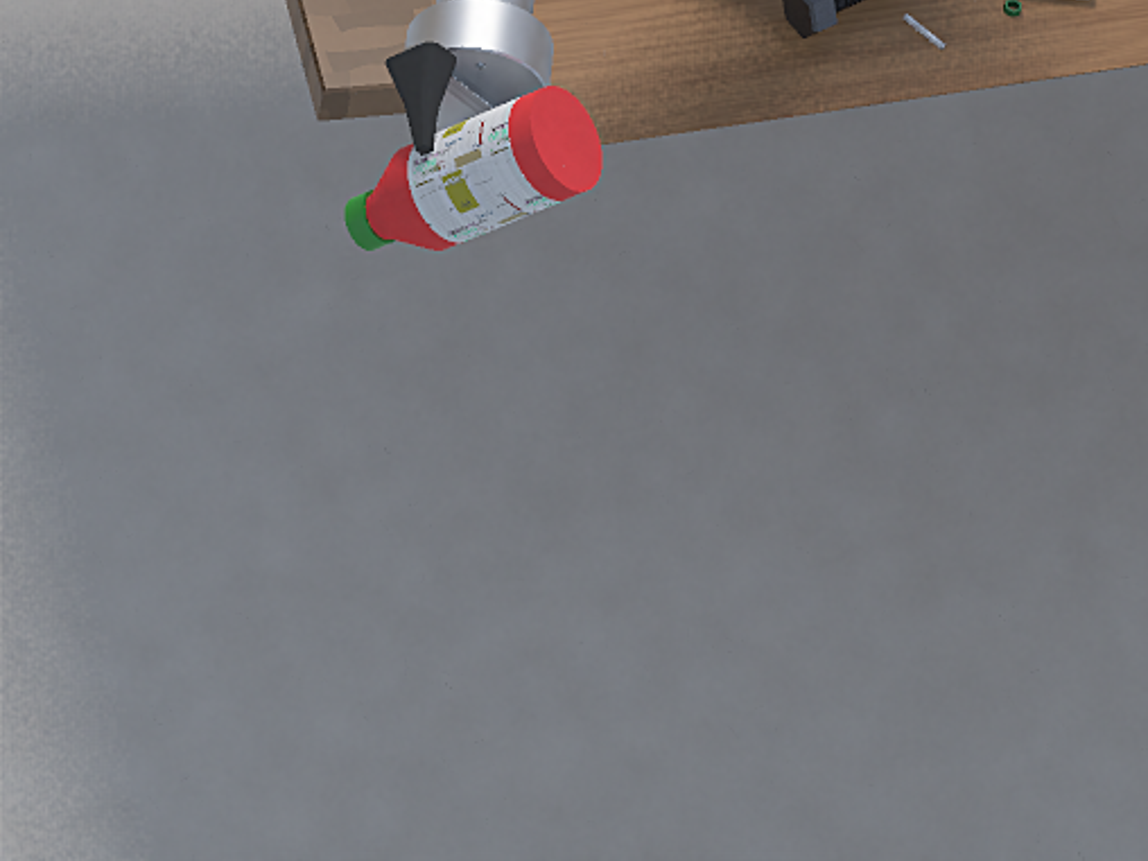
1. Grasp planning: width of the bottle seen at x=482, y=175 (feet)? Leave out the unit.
0.2
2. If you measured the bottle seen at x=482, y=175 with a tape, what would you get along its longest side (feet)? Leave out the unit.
0.5
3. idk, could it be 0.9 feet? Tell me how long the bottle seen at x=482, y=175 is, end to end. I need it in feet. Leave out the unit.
0.5
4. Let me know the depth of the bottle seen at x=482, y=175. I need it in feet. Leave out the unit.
10.5
